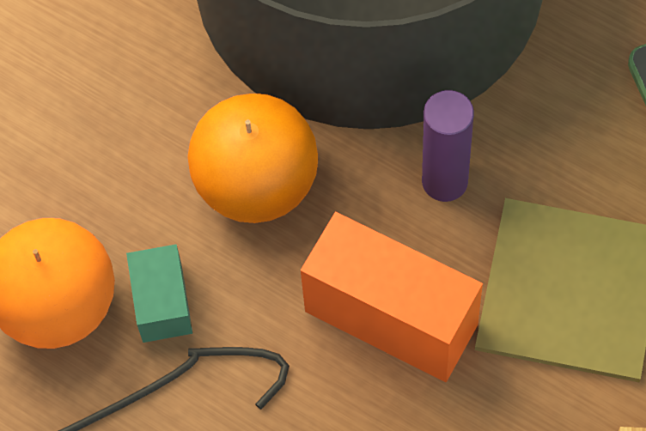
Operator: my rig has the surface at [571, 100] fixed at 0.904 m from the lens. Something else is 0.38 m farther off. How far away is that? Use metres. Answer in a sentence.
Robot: That comes to 1.284 m.
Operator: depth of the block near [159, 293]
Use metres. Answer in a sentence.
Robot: The block near [159, 293] sits 0.847 m from the camera.
